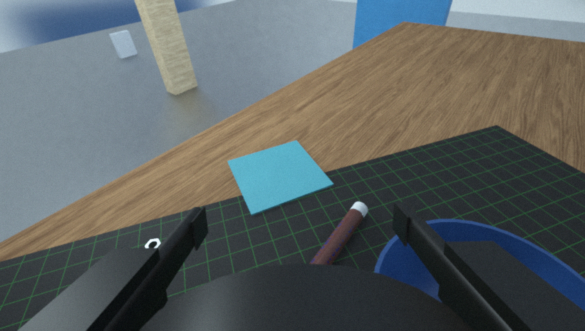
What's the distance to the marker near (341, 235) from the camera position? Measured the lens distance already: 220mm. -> 220mm
